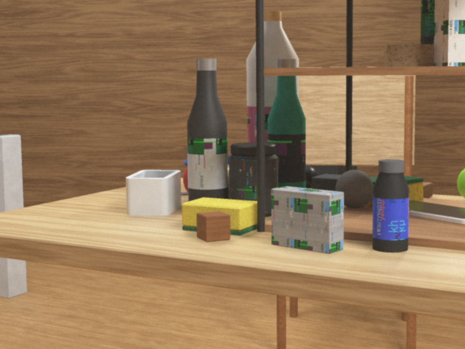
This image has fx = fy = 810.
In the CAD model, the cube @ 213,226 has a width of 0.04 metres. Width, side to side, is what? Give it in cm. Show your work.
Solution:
Physical size ≈ 4.0 cm (as stated)
There's nothing to calculate: the width is 4.0 cm.
